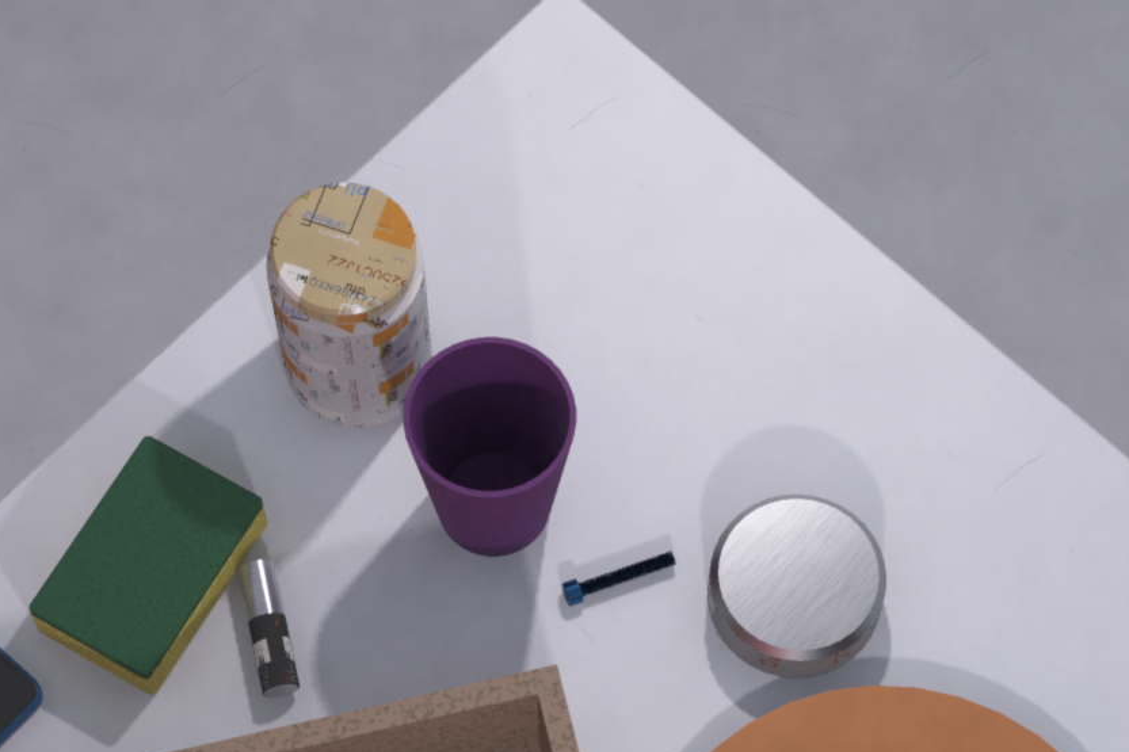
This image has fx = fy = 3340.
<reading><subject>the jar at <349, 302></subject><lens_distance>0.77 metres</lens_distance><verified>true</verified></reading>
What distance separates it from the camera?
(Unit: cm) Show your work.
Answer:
Distance = 77.0 cm (your figure)
Answer: 77.0 cm
